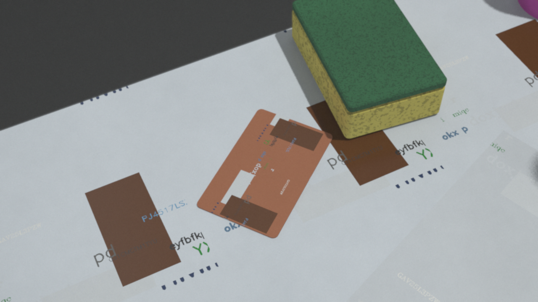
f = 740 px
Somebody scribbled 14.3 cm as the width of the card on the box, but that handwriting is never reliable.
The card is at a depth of 46.1 cm.
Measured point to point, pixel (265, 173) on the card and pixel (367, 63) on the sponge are 9.6 cm apart.
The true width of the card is 5.4 cm.
